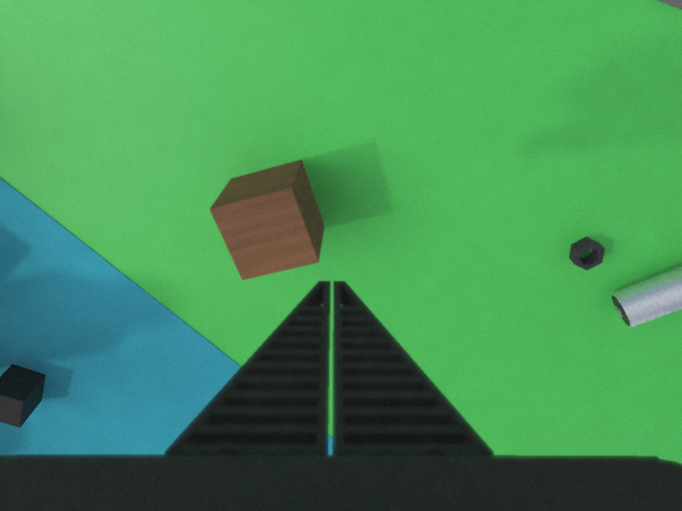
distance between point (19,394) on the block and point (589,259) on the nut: 31.2 centimeters
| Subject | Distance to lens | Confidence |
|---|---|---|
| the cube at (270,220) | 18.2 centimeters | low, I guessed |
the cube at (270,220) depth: 18.5 centimeters
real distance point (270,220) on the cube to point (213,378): 13.4 centimeters
